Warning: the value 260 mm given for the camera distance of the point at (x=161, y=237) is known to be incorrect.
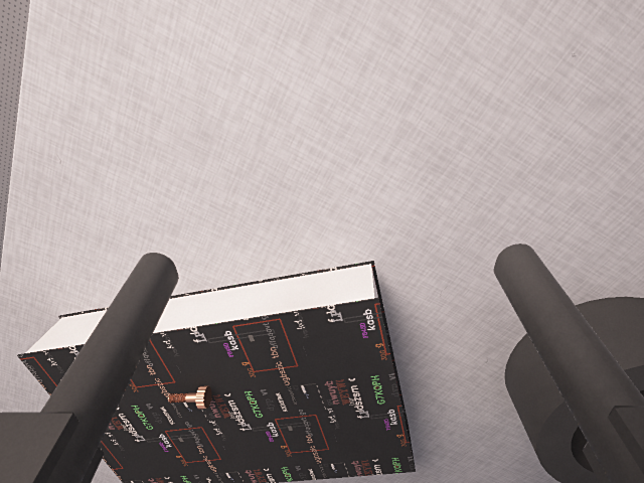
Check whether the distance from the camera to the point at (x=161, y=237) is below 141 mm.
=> no
